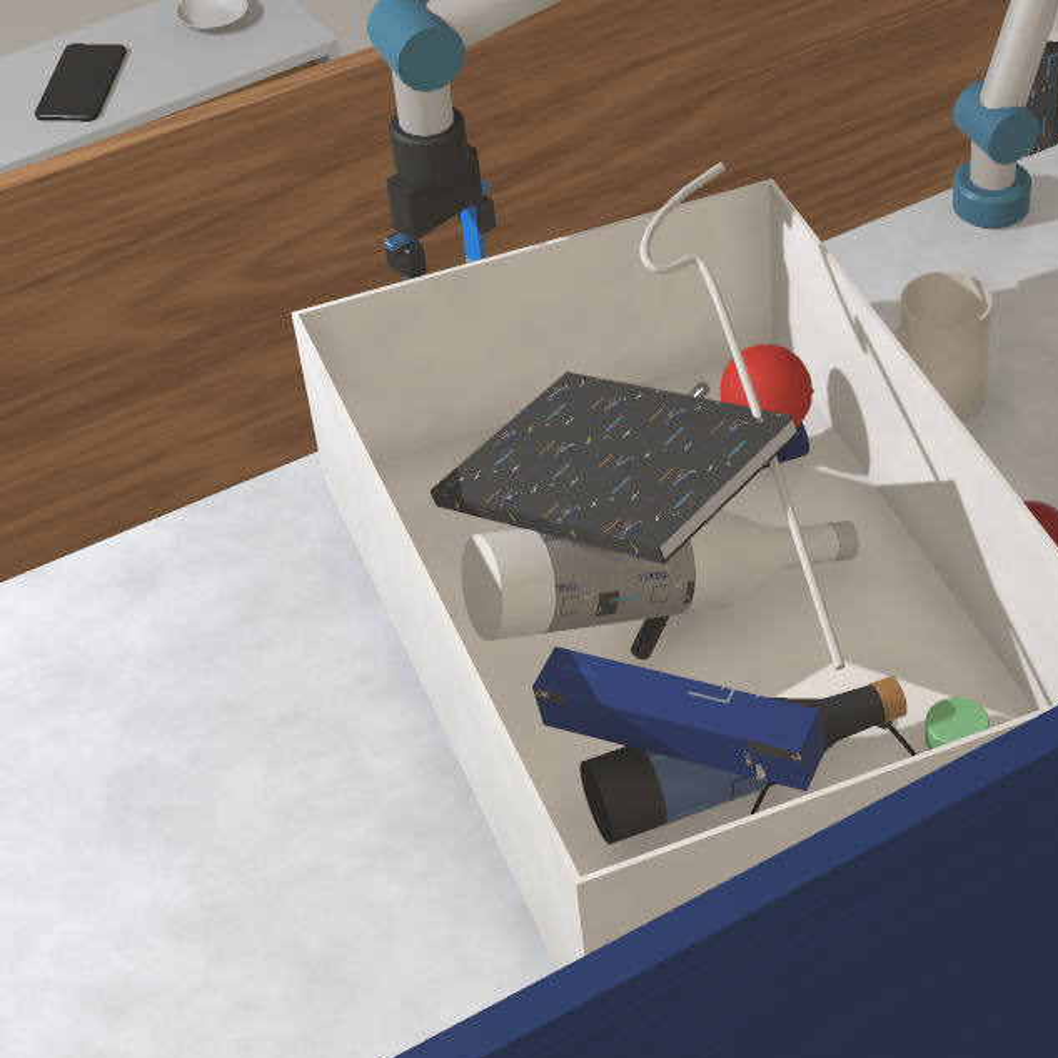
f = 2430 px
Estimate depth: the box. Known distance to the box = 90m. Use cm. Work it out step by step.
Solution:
90m can't be right, so I'll go by the picture.
Real size ≈ 20.4 cm
Opposite edges: (535, 681), (823, 753)
Size in the image = √((823 − 535)² + (753 − 681)²) = 297 px
Depth = focal length × real size / size in the image = 2430 × 20.4 / 297 = 166.9 cm
